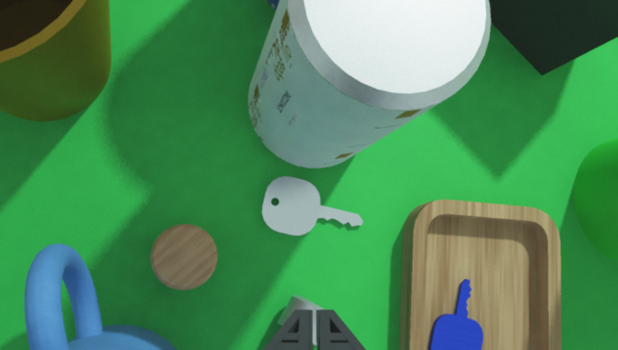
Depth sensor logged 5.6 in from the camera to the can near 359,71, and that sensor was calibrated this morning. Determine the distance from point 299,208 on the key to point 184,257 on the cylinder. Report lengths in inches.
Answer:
2.3 in.
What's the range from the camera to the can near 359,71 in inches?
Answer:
5.6 in.
